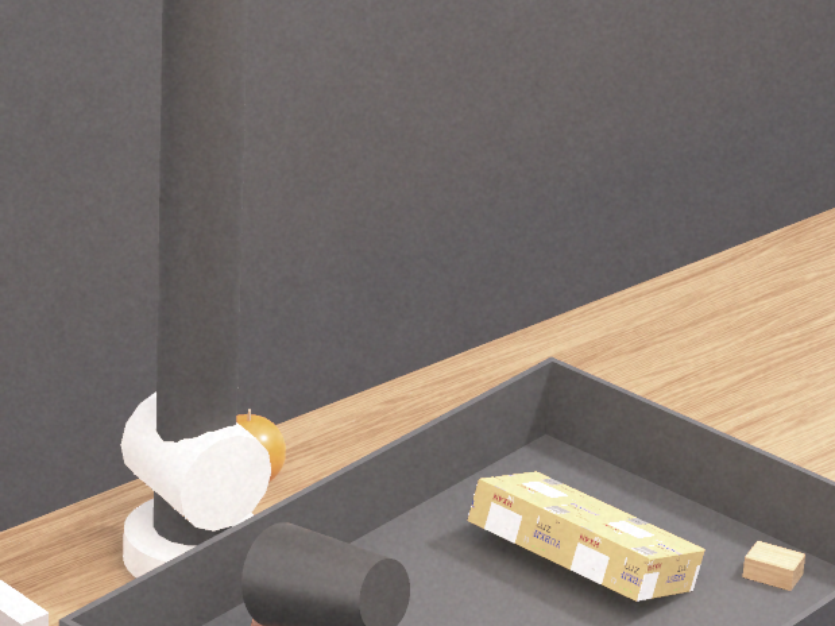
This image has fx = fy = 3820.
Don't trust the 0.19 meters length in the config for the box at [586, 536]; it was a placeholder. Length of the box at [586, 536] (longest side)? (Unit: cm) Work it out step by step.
Distance ≈ 310.3 cm
Opposite edges: (477, 485), (694, 586)
Size in the image = √((694 - 477)² + (586 - 485)²) = 239 px
Real size = distance × size in the image / focal length = 310.3 × 239 / 3820 = 19.4 cm
